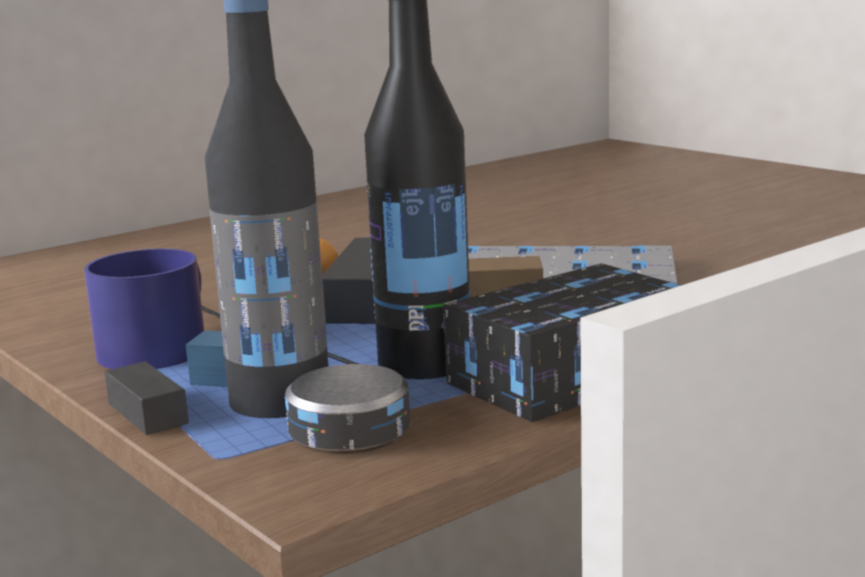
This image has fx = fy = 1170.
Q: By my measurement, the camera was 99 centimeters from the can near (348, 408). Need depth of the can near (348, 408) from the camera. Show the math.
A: Depth = 99.0 cm (from the question)
So the depth is 99.0 cm.
